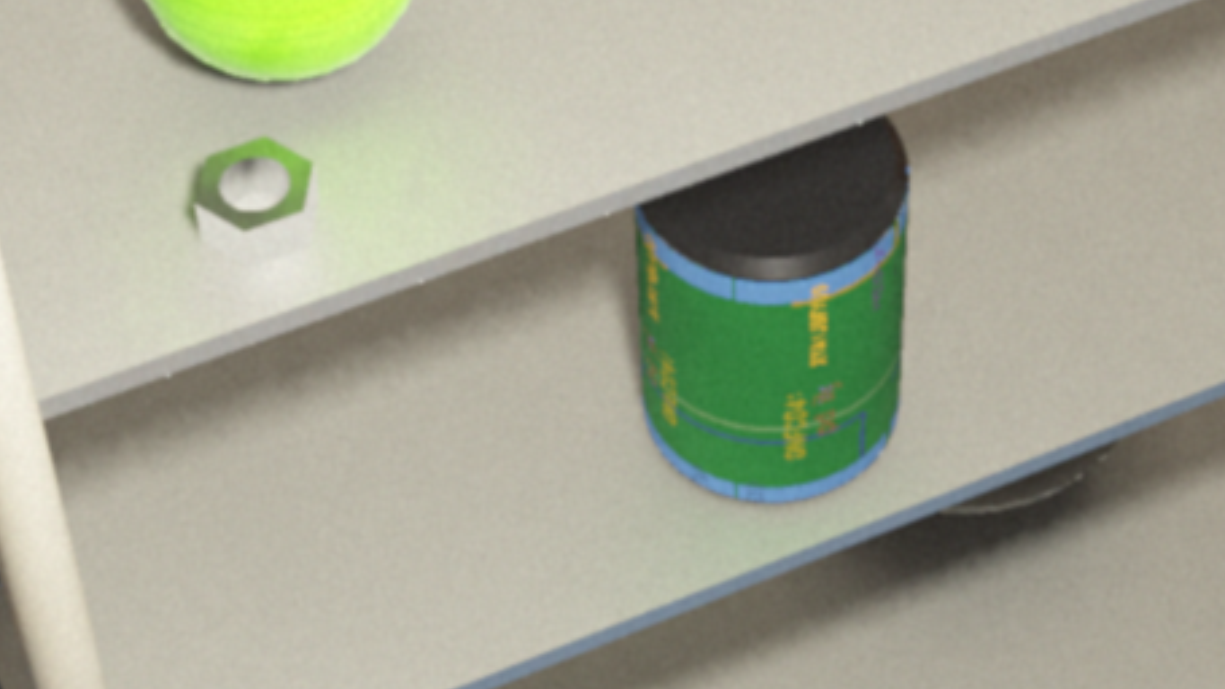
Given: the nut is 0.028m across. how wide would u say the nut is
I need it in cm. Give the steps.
Actual size ≈ 2.8 cm (as stated)
Answer: 2.8 cm
